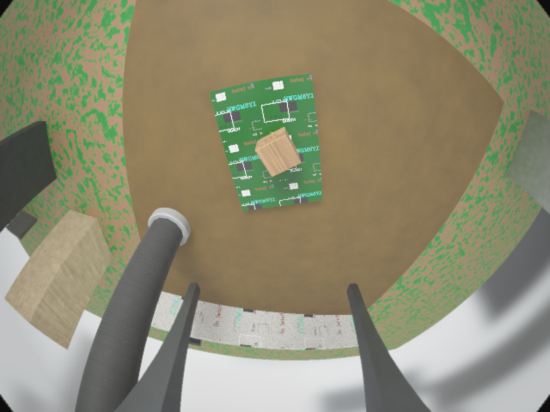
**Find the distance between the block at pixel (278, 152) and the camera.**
252 millimetres, roughly.

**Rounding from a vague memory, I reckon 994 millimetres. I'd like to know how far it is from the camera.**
The block at pixel (278, 152) sits about 252 millimetres away.

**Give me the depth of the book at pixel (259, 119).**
It's about 268 millimetres away.

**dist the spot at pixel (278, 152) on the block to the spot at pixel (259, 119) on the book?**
Straight line: 60 millimetres.

